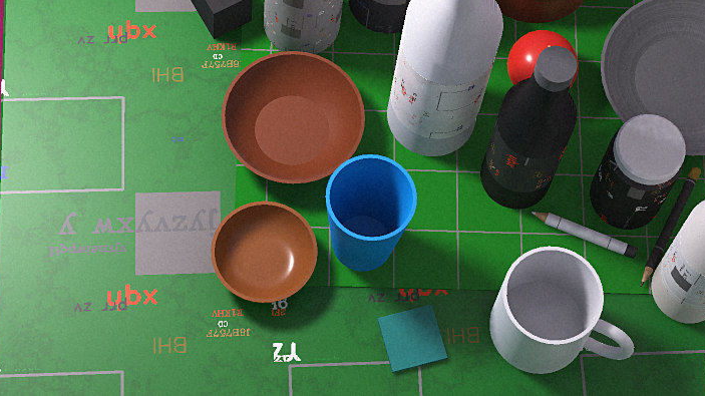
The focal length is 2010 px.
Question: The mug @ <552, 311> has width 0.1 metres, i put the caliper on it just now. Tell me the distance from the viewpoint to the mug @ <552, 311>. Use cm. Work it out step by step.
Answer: True size ≈ 10.0 cm (as stated)
Edges: (490, 320), (602, 299)
Size in pixels = √((602 - 490)² + (320 - 299)²) = 114 px
Depth = focal length · true size / size in pixels = 2010 · 10.0 / 114 = 176.3 cm
